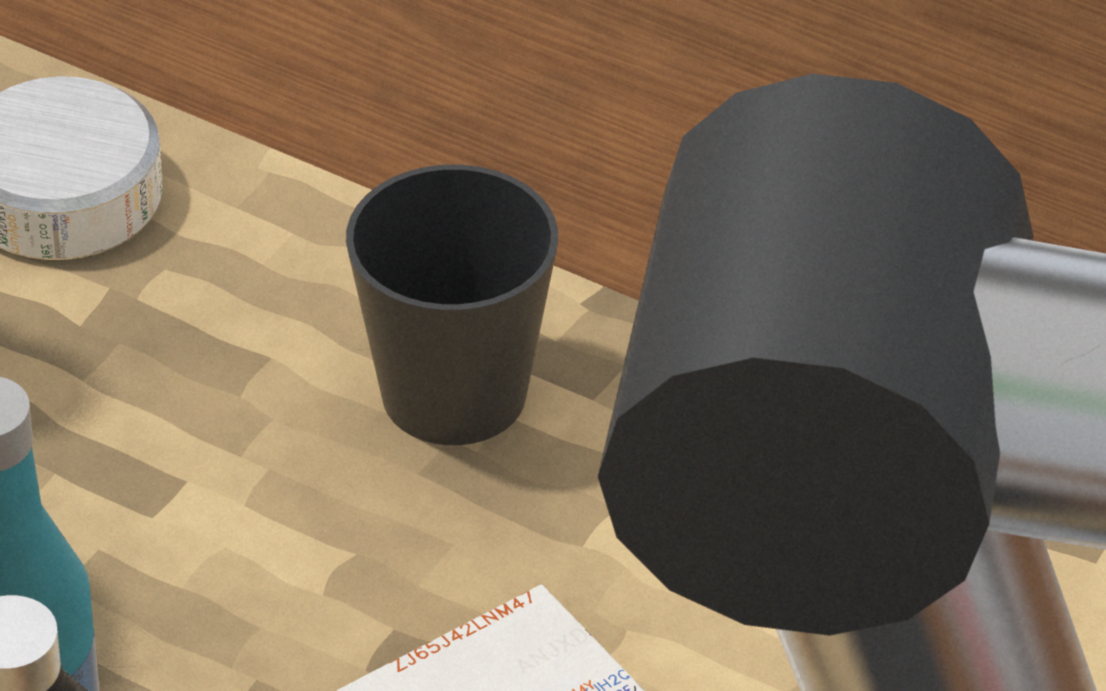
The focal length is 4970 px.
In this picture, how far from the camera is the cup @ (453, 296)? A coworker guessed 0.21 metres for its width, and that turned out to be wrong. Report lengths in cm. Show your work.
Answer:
True size ≈ 7.7 cm
Edge pixels: (364, 324), (549, 282)
Apparent size = √((549 − 364)² + (324 − 282)²) = 190 px
Distance = focal length × true size ÷ apparent size = 4970 × 7.7 ÷ 190 = 201.4 cm
